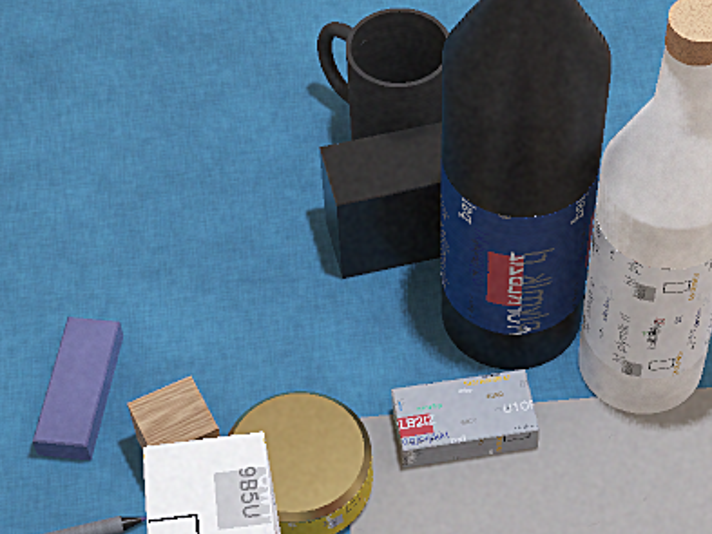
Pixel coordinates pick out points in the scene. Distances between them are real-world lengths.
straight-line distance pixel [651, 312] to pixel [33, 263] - 407 mm
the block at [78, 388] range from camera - 1041 mm
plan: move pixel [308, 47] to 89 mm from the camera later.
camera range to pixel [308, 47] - 1217 mm
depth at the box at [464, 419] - 1011 mm
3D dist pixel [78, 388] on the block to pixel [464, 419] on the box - 231 mm
